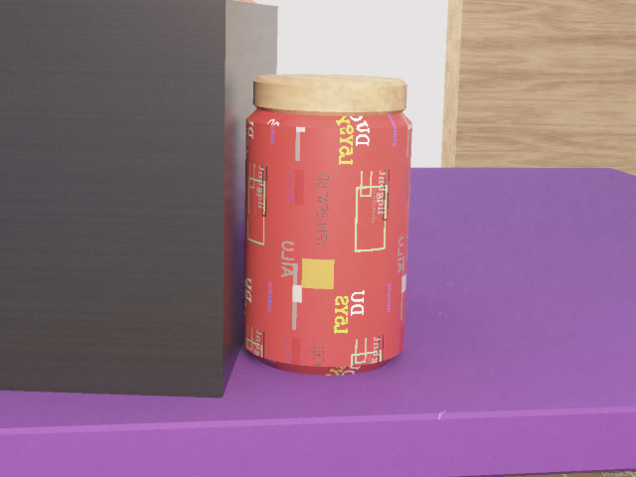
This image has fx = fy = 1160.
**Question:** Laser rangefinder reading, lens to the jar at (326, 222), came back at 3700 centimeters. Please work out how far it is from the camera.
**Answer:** Roughly 52.2 centimeters. The 3700 centimeters figure must have the wrong number or unit.

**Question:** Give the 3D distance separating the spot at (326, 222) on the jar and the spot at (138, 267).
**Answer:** Estimated: 8.7 centimeters.

